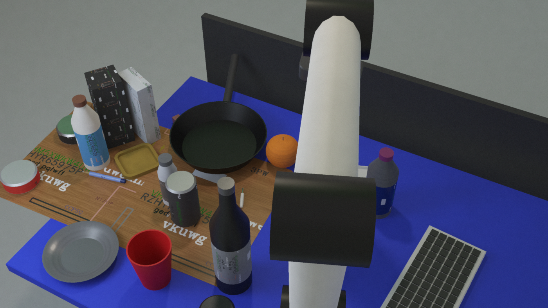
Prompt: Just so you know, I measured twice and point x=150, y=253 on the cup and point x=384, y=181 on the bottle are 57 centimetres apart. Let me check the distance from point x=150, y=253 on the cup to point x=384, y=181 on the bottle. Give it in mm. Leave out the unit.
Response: 570

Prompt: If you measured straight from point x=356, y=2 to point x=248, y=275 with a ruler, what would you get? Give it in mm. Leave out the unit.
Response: 649

